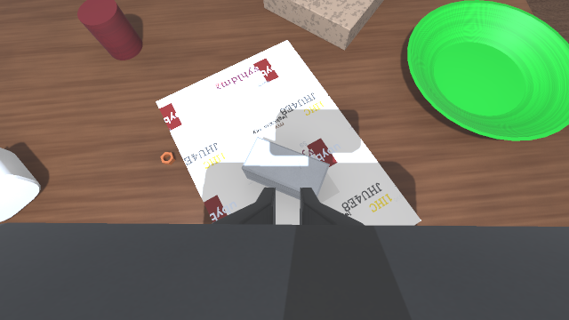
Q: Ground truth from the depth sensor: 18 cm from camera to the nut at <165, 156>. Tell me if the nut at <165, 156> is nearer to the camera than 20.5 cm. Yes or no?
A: yes
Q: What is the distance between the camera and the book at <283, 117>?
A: It's 18.2 cm away.
